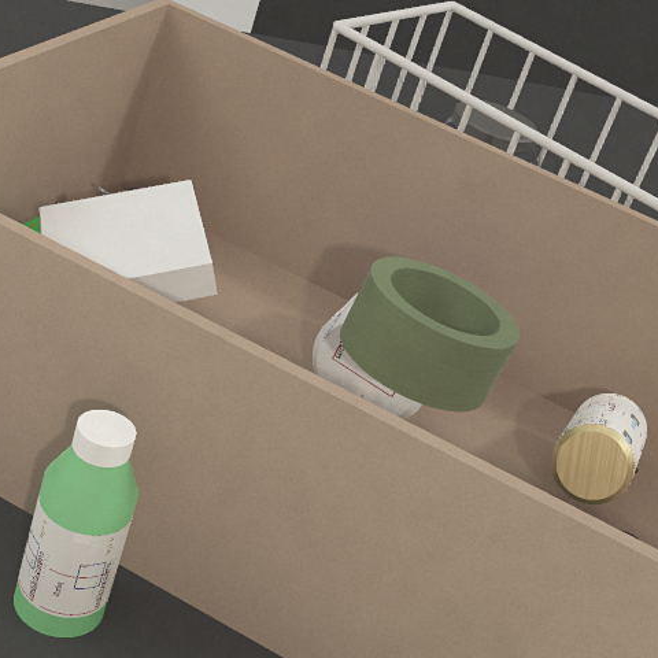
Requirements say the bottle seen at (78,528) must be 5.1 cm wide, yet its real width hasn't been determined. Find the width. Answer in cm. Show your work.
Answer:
Depth ≈ 72.2 cm
Edges: (34, 511), (125, 535)
Apparent size = √((125 − 34)² + (535 − 511)²) = 94 px
Focal length ≈ 1410 px
Real size = depth × apparent size ÷ focal length = 72.2 × 94 ÷ 1410 = 4.8 cm
